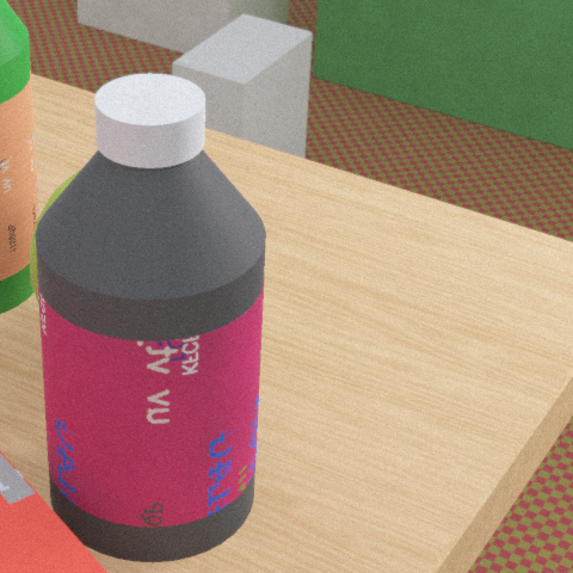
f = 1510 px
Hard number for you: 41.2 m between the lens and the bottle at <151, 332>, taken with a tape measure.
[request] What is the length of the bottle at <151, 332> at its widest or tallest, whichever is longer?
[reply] 14.9 cm
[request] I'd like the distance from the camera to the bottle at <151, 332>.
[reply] That 41.2 m doesn't fit this picture. I'd estimate 41.2 cm.
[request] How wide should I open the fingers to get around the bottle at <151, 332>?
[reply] 6.4 cm
